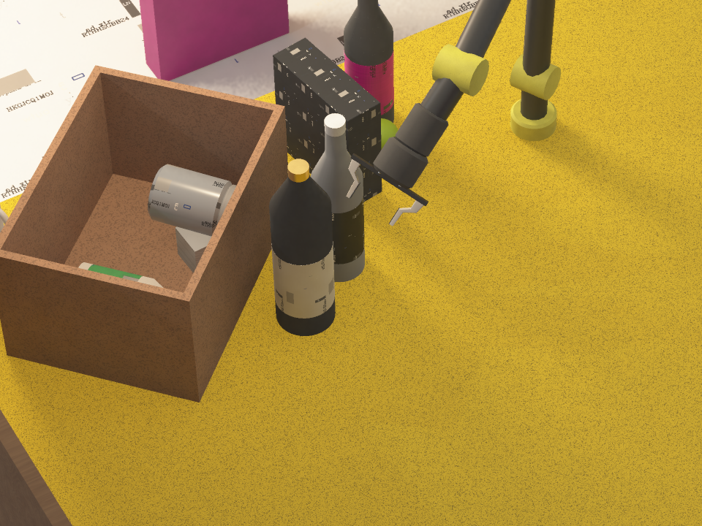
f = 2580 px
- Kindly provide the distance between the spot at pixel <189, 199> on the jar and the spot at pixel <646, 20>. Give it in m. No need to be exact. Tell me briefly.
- 0.9 m or so.
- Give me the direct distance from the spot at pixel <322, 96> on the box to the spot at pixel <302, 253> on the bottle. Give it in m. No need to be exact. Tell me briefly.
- Just about 0.3 m.
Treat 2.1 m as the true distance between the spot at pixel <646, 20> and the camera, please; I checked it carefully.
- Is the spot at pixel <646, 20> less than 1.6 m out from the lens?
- No
